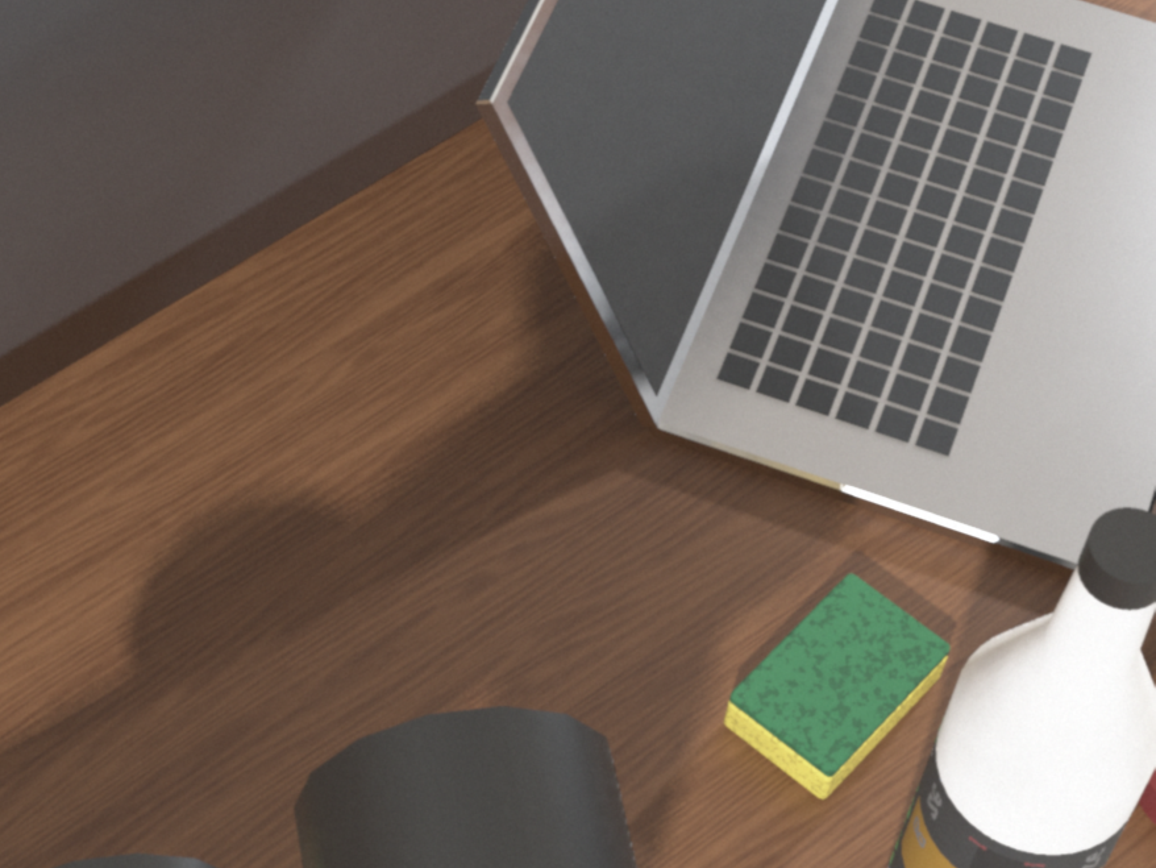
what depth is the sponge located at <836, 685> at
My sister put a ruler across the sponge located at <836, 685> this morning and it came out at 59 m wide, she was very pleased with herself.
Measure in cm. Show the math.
59 m can't be right, so I'll go by the picture.
Physical size ≈ 5.9 cm
Endpoints: (786, 637), (887, 732)
Size in pixels = sqrt((887 - 786)^2 + (732 - 637)^2) = 139 px
Focal length ≈ 2980 px
Distance = focal length * physical size / size in pixels = 2980 * 5.9 / 139 = 126.5 cm
